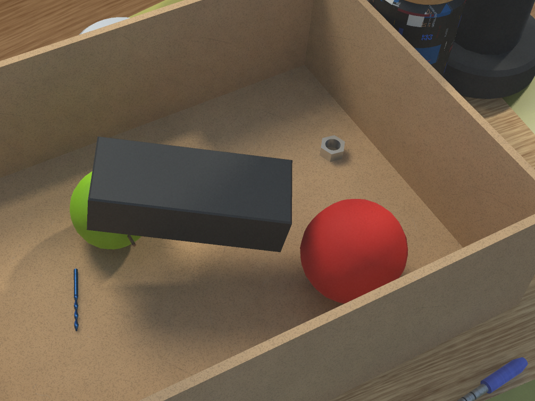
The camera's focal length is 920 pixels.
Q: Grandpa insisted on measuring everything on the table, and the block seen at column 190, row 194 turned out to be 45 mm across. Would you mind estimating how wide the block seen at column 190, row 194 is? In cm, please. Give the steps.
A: True span = 4.5 cm (from the question)
Answer: 4.5 cm
